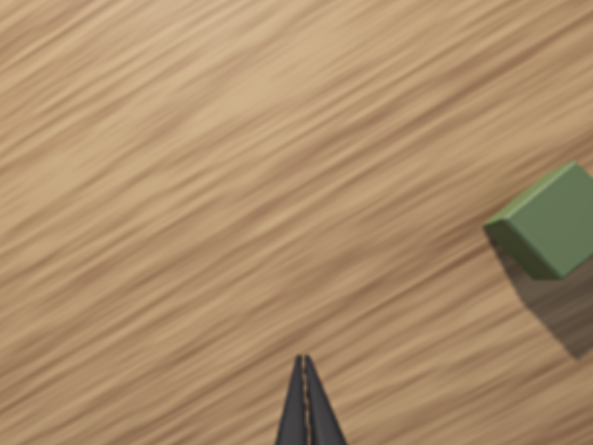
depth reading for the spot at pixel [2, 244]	0.198 meters
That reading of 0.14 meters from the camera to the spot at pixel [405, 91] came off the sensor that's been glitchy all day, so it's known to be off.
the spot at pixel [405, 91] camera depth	0.198 meters
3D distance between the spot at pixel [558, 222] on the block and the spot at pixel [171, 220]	0.168 meters
